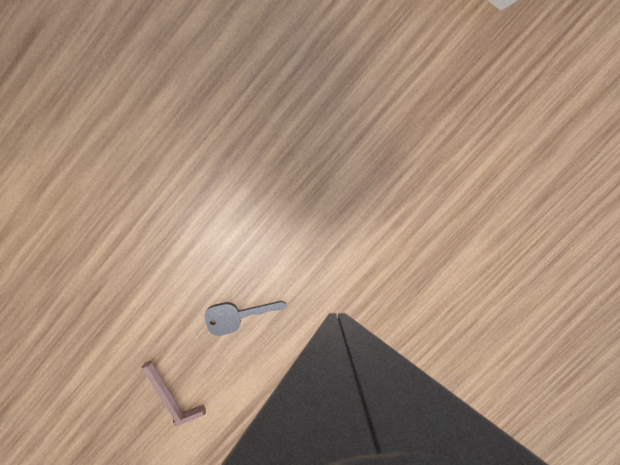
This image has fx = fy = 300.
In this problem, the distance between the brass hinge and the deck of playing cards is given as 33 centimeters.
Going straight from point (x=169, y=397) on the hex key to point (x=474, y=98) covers 29 centimeters.
